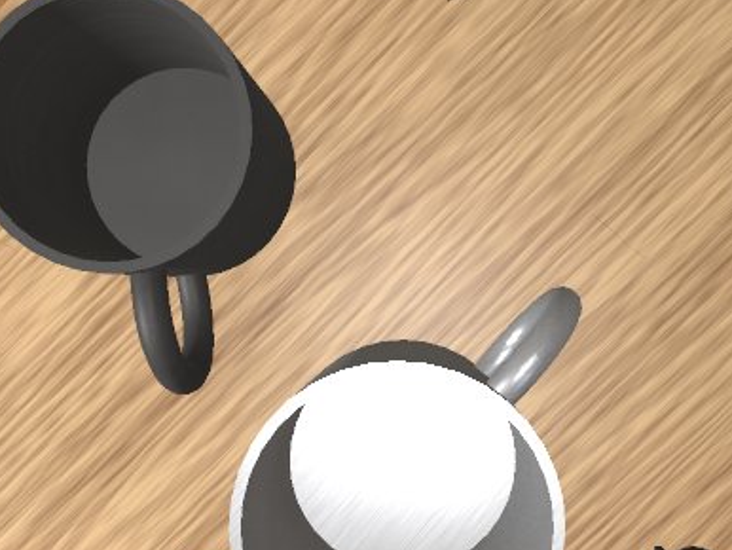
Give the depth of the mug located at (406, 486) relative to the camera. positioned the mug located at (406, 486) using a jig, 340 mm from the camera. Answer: 340 mm
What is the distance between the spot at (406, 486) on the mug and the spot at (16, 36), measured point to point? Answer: 188 mm
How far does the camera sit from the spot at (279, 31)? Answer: 348 mm
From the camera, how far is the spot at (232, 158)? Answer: 345 mm
